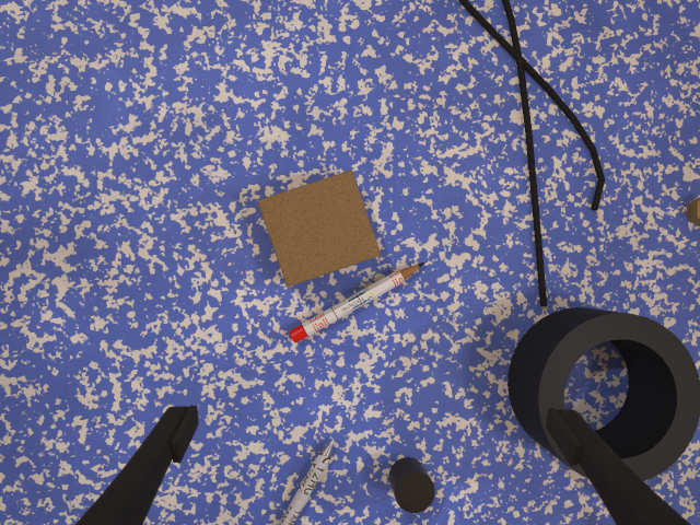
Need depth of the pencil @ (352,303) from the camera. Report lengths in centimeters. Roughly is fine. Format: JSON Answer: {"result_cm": 34}
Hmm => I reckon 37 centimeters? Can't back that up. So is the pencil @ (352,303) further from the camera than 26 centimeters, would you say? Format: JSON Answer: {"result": true}
